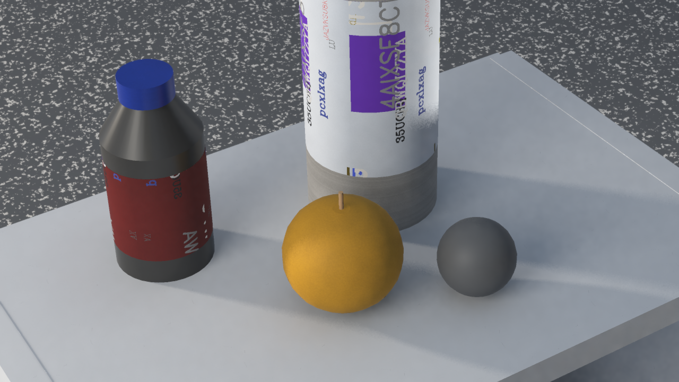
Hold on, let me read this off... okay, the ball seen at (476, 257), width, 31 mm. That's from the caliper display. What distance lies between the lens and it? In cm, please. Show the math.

True size = 3.1 cm (your figure)
Opposite edges: (436, 257), (516, 257)
Apparent size = 516 - 436 = 80 px
Focal length ≈ 1480 px
Distance = focal length · true size / apparent size = 1480 · 3.1 / 80 = 57.4 cm
